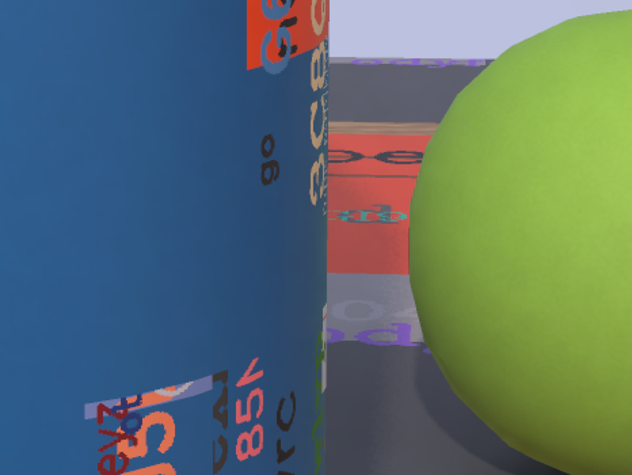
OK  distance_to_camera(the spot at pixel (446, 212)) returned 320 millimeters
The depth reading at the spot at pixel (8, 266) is 160 millimeters.
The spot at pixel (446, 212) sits 320 millimeters from the camera.
